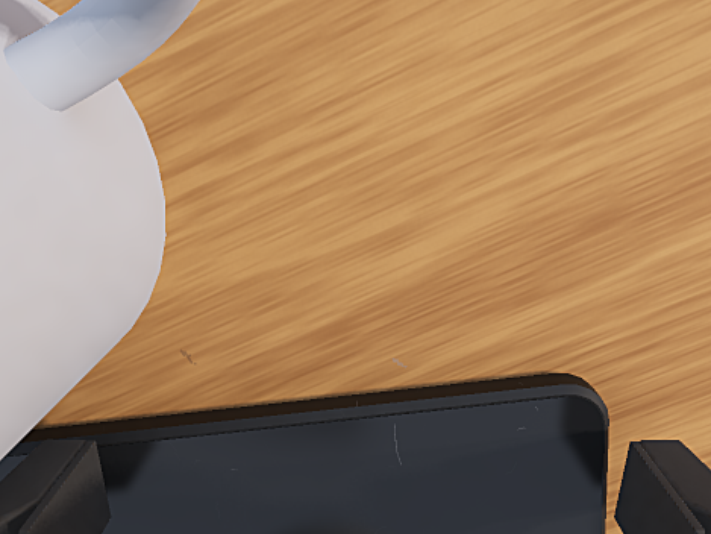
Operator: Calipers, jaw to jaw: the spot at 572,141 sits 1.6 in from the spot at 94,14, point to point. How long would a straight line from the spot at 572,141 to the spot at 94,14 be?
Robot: 1.6 in.
